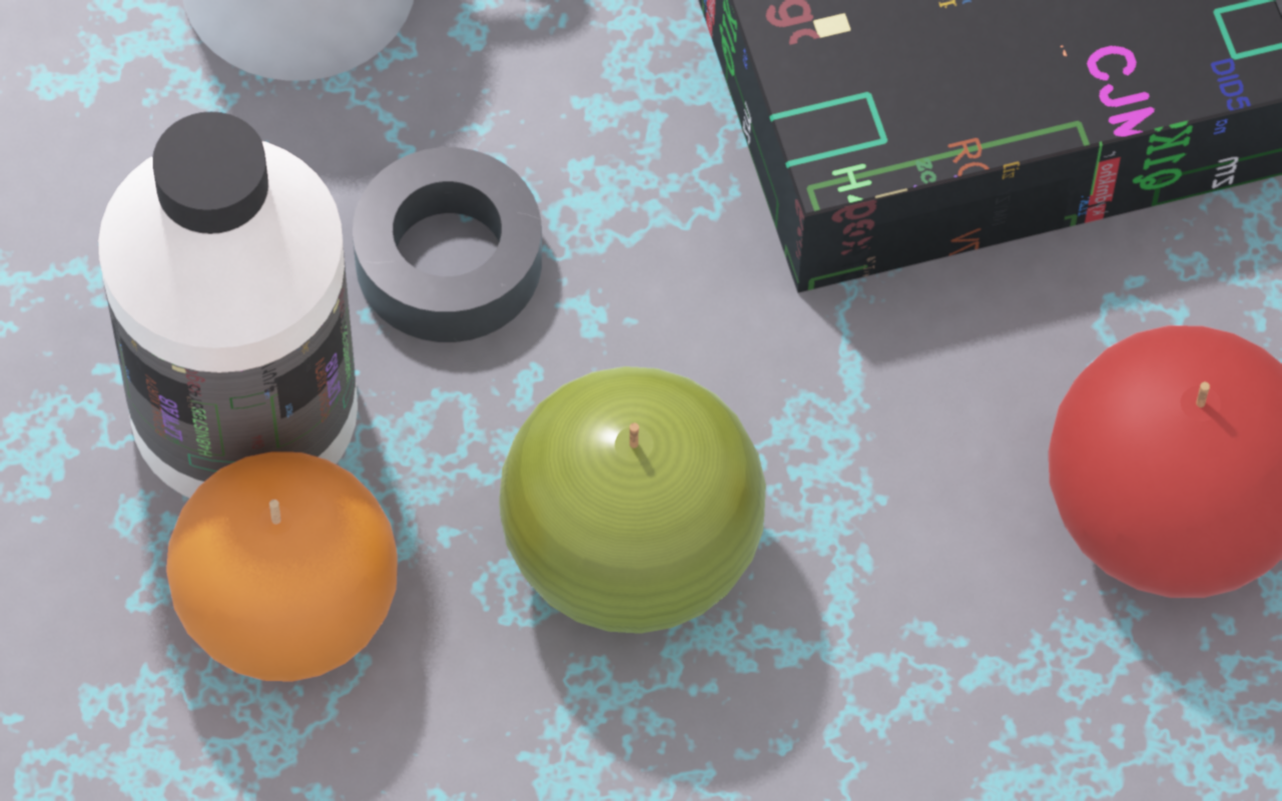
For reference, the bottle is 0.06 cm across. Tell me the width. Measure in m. I think there's been a mix-up: it looks like 0.06 m, not 0.06 cm.
